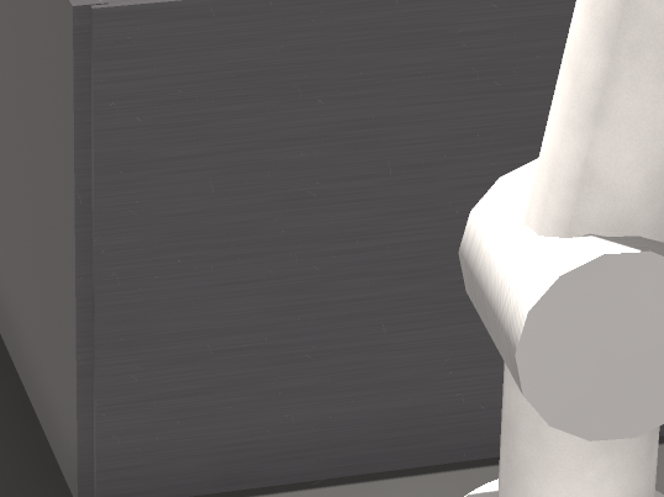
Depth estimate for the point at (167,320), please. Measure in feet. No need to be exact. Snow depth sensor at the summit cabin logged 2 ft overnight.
5 ft
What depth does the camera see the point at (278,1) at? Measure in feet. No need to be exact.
5 ft
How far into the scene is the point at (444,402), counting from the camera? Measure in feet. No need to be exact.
5 ft
